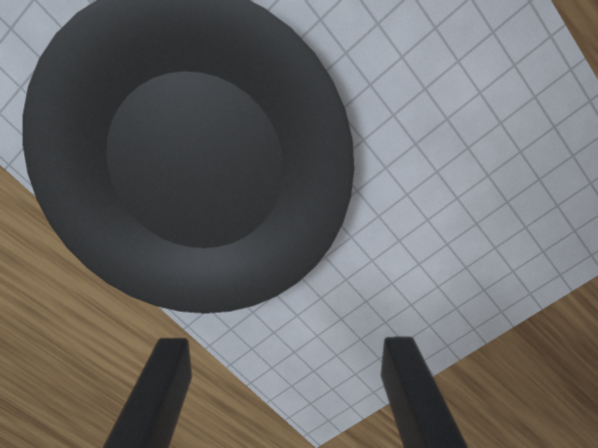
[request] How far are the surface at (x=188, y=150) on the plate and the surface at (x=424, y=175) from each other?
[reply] 137 mm
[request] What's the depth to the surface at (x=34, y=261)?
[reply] 252 mm
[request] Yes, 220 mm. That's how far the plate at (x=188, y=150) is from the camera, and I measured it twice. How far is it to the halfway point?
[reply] 110 mm
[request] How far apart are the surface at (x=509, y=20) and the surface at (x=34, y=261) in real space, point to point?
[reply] 312 mm
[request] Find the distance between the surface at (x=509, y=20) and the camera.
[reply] 197 mm
